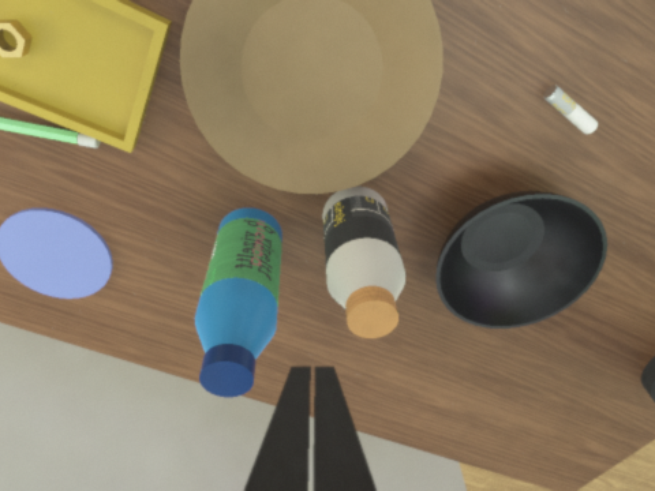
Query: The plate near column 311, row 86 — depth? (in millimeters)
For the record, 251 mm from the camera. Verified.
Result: According to the information above, 251 mm.
